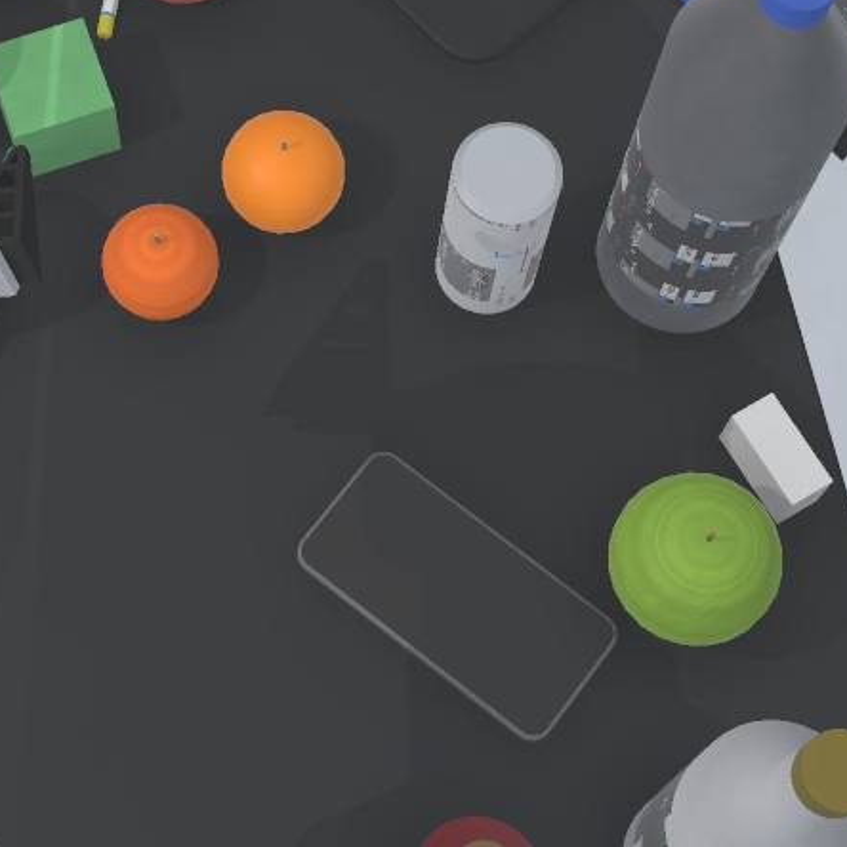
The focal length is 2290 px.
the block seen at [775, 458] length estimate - 0.056 m
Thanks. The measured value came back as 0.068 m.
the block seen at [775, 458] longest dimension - 0.068 m
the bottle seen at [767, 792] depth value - 1.079 m
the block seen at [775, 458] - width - 0.045 m
